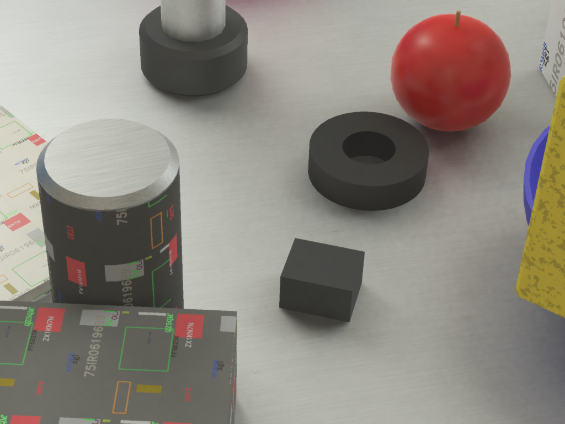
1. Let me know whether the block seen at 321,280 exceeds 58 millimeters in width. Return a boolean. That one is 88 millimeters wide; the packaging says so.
true
